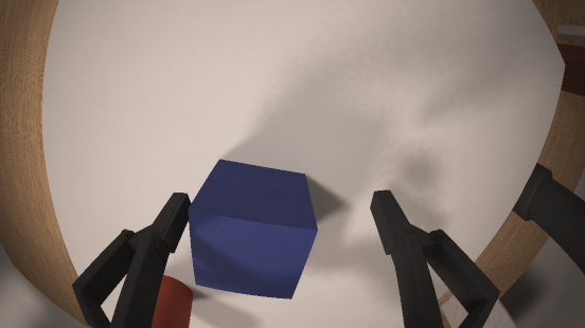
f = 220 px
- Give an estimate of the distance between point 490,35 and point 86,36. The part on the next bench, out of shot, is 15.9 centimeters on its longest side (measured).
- 35.7 centimeters.
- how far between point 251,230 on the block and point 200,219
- 2.6 centimeters.
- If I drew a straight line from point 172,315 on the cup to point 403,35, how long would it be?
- 32.4 centimeters.
